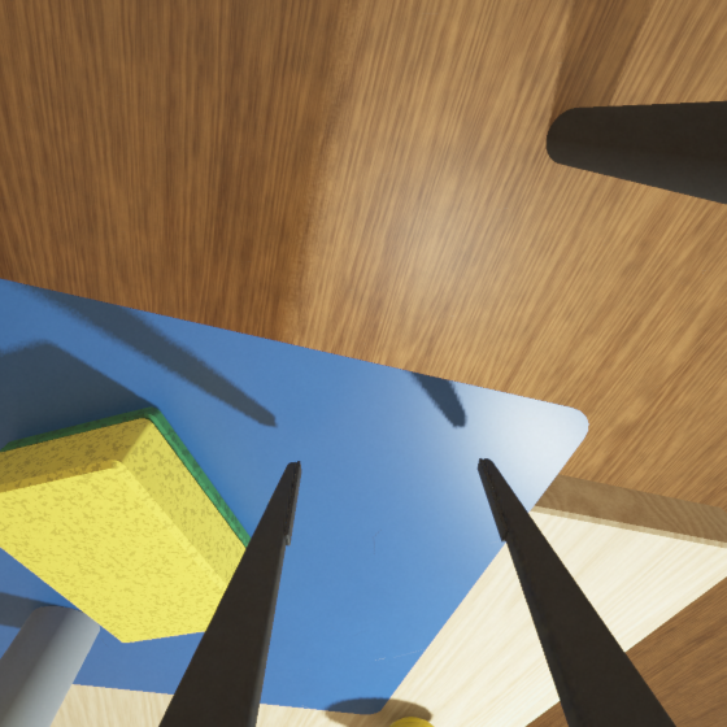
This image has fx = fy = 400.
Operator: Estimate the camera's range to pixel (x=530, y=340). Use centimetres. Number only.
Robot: 93.6
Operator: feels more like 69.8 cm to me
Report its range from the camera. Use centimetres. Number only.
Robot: 93.6
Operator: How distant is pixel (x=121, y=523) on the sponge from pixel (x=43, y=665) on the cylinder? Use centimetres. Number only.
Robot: 15
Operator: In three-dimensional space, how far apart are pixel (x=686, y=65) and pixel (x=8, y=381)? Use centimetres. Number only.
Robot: 98.2
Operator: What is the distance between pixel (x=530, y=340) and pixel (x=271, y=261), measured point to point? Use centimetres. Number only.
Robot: 61.8
